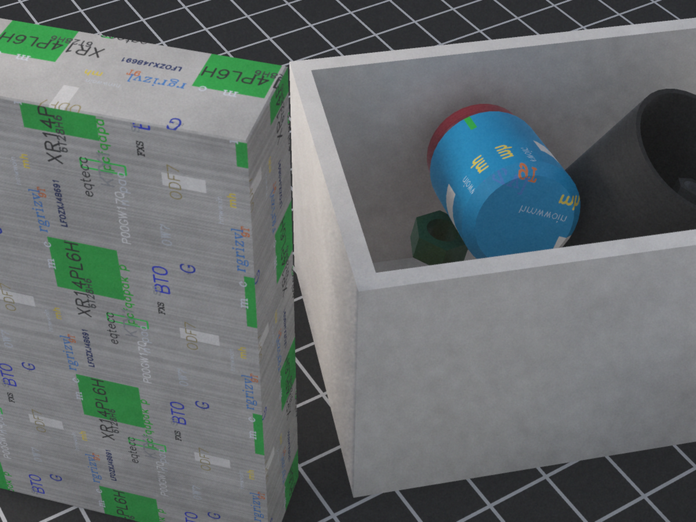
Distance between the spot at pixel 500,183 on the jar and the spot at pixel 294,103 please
14.3 cm.
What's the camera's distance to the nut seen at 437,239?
75.8 cm.
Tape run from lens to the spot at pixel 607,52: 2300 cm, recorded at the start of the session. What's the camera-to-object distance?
Roughly 78.5 cm. The 2300 cm figure must have the wrong number or unit.
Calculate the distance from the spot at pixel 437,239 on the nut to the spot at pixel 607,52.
16.3 cm.
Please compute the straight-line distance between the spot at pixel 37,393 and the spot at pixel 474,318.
23.2 cm.
